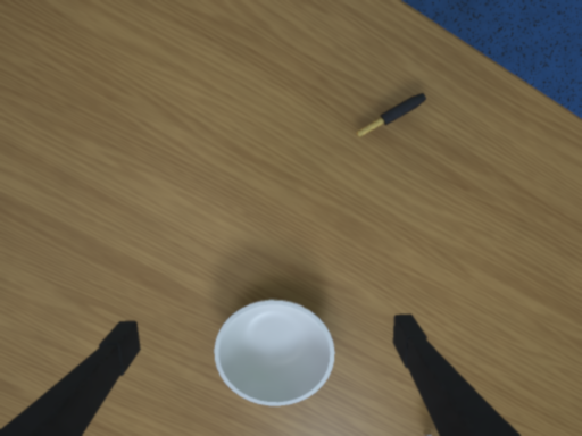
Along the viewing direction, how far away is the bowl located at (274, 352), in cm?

26.7 cm

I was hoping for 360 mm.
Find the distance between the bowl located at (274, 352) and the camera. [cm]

26.7 cm

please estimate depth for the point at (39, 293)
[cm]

26.1 cm

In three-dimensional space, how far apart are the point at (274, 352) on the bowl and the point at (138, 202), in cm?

14.4 cm

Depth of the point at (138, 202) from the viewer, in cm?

24.4 cm

